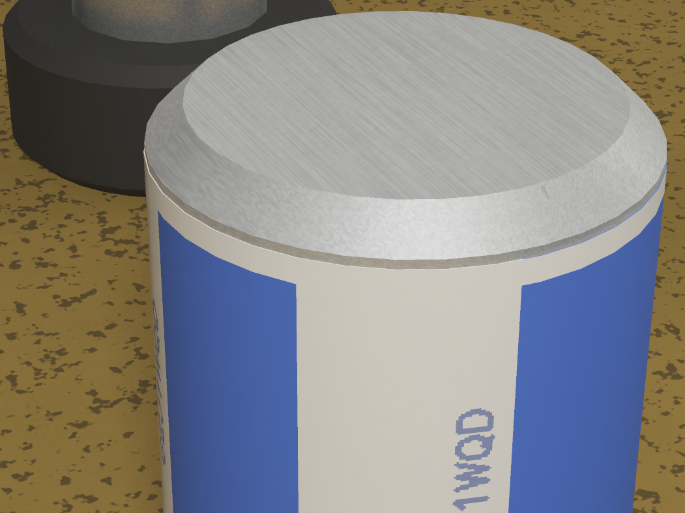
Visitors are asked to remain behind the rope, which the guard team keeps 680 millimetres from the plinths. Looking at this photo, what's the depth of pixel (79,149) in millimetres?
roughly 451 millimetres
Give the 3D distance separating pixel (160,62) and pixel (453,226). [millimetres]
roughly 280 millimetres
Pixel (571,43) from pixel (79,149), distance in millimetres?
roughly 161 millimetres
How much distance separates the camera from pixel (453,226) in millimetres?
roughly 169 millimetres
